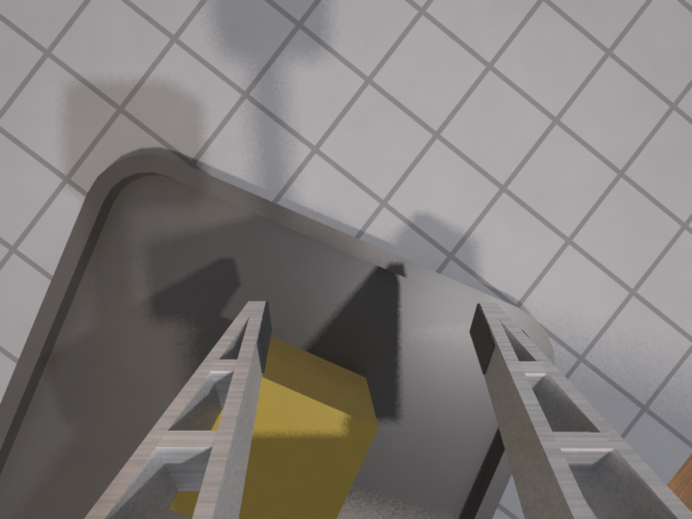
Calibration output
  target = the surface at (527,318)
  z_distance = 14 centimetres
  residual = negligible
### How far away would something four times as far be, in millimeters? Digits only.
560

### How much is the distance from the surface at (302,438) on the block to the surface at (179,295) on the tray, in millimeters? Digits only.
67

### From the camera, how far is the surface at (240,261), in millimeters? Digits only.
142

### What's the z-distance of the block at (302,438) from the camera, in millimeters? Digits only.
105

